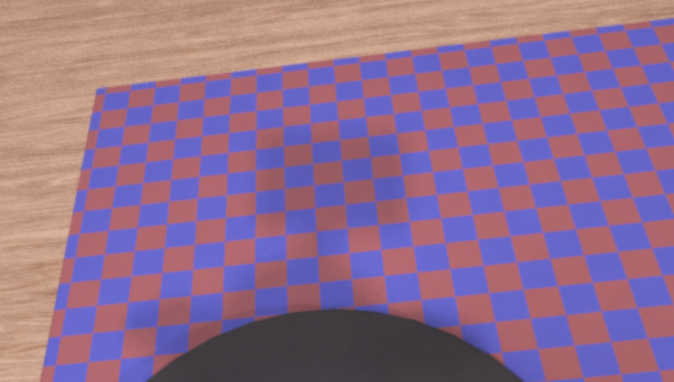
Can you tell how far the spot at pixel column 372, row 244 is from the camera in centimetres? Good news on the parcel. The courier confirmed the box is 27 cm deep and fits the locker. 49.7 cm
